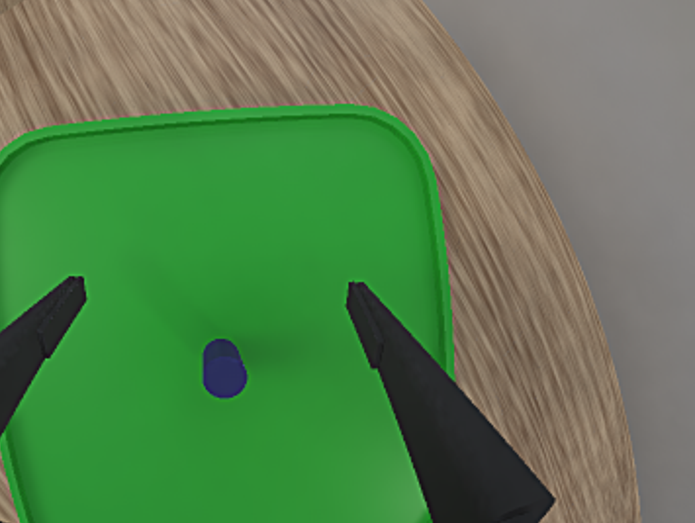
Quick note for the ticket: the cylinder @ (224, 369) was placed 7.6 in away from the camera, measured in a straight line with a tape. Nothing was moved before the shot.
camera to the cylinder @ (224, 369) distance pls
7.6 in.
